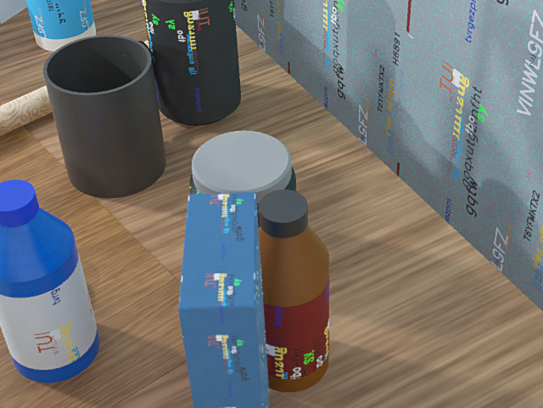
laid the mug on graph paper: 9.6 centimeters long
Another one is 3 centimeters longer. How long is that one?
12.6 centimeters
